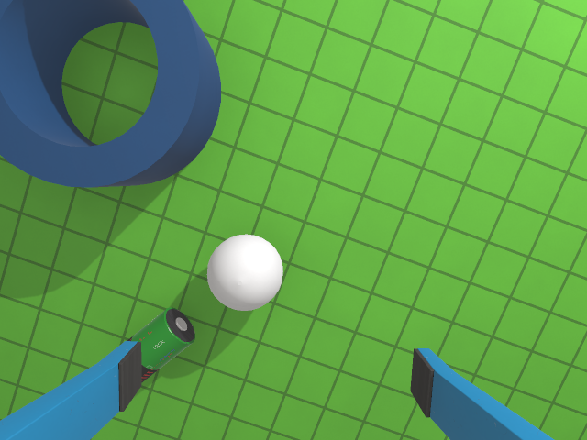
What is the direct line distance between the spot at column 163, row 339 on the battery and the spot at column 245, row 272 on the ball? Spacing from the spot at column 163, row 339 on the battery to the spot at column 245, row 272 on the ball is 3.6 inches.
Straight line: 3.6 inches.

